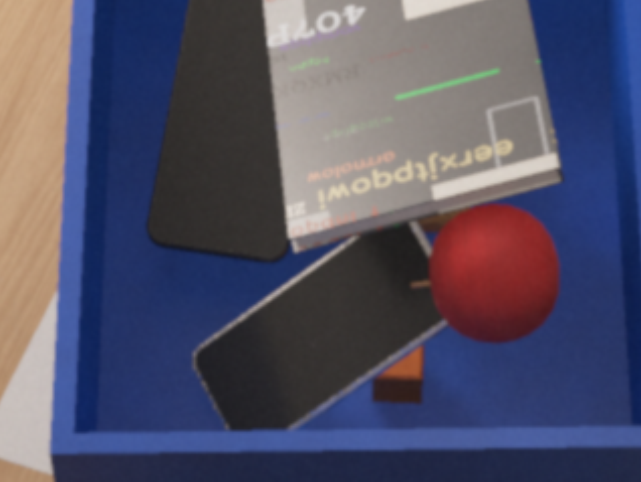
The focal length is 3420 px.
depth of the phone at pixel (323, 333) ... 175 cm
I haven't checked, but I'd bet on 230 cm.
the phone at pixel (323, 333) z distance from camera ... 175 cm
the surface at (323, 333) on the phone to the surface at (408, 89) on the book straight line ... 13 cm
